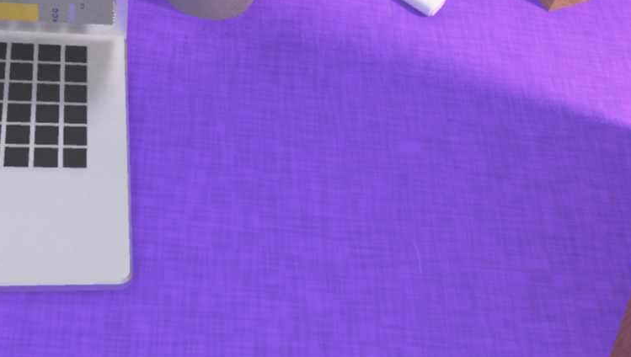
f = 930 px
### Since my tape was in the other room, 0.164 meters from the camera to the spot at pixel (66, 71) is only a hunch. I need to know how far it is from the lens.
0.676 meters.

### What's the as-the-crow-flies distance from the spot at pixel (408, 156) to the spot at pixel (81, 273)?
My estimate is 0.266 meters.

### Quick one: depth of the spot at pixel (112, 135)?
It's 0.654 meters away.

